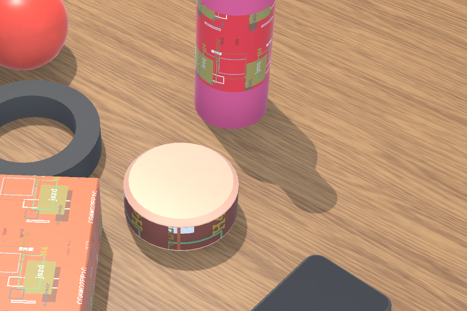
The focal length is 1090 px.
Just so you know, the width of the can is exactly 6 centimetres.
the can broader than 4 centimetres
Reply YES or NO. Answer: YES
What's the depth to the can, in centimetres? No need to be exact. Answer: 57 centimetres
